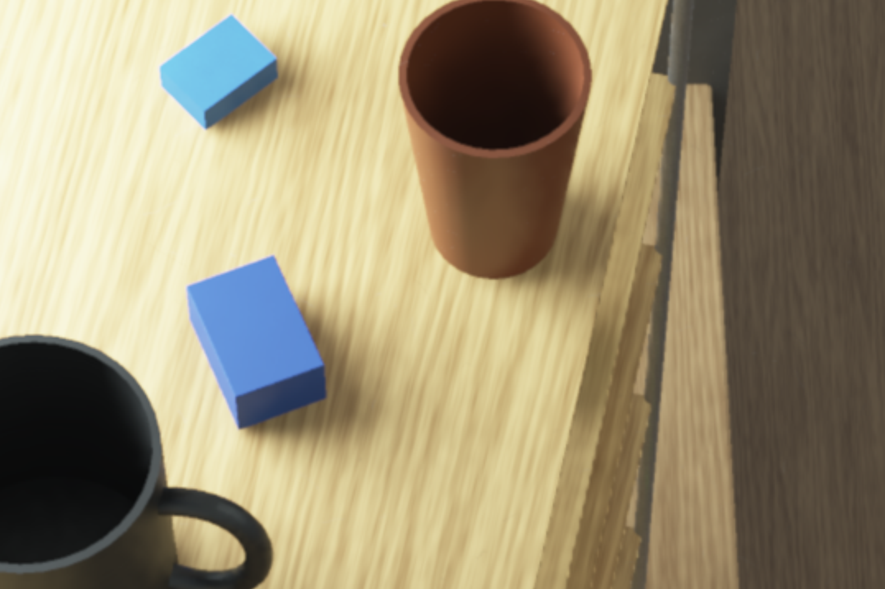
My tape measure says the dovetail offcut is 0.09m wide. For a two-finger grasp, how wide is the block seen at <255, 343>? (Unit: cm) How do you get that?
Distance ≈ 156.9 cm
Endpoints: (210, 362), (303, 321)
Span in pixels = √((303 - 210)² + (362 - 321)²) = 102 px
Focal length ≈ 4410 px
True span = distance × span in pixels / focal length = 156.9 × 102 / 4410 = 3.6 cm
